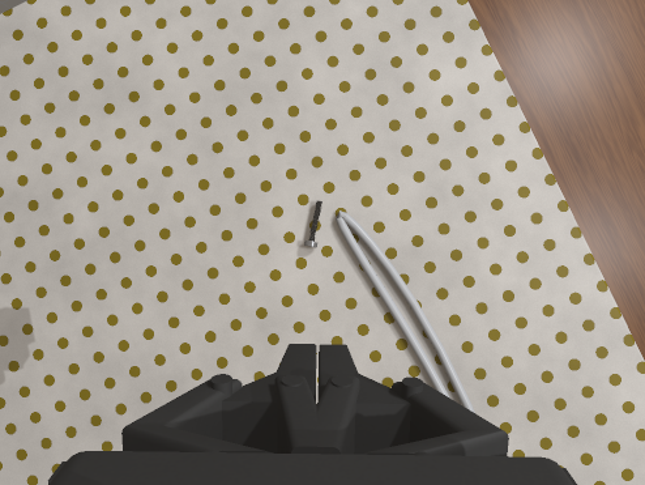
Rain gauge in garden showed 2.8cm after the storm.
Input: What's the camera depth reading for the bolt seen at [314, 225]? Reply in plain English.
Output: The bolt seen at [314, 225] is at a depth of 38.3cm.
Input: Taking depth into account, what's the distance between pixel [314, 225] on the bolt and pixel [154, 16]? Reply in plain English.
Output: Straight-line distance, pixel [314, 225] on the bolt to pixel [154, 16]: 19.8cm.
